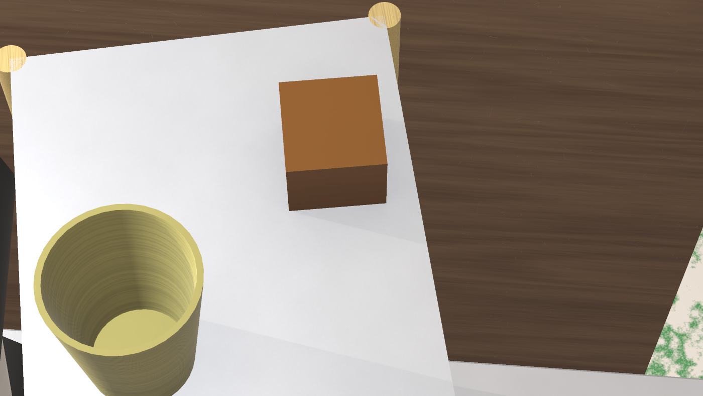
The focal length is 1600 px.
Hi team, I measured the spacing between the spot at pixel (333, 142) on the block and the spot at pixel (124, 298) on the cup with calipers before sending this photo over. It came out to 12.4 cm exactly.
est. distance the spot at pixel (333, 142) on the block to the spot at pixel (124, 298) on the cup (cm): 12.4
